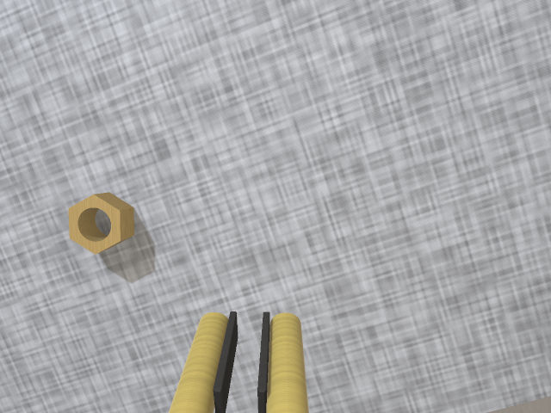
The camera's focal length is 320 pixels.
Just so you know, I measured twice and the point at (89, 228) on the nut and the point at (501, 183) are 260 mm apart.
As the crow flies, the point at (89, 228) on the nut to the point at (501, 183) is 260 mm.
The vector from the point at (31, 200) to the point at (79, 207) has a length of 49 mm.
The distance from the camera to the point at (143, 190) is 210 mm.
